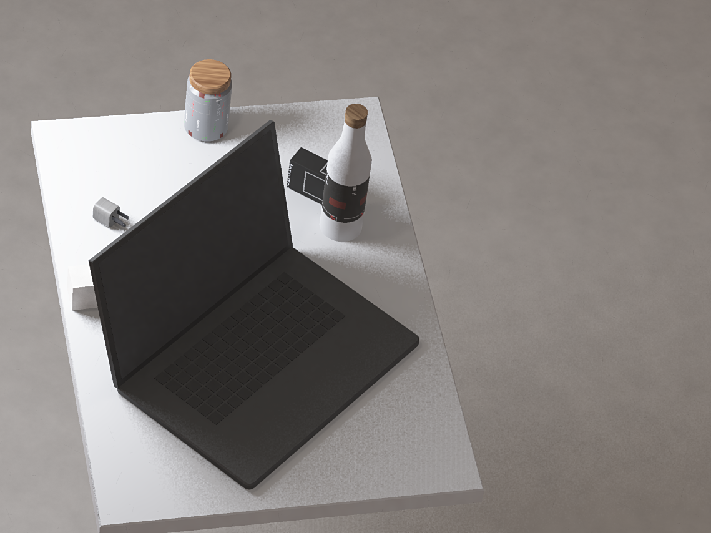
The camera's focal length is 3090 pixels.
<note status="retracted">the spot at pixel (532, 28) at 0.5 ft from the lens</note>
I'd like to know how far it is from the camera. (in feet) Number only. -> 19.5
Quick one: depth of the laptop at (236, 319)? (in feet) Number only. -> 13.7
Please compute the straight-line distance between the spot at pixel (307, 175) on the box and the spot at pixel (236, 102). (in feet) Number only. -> 4.7
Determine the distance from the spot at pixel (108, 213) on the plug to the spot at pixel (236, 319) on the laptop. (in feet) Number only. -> 0.8
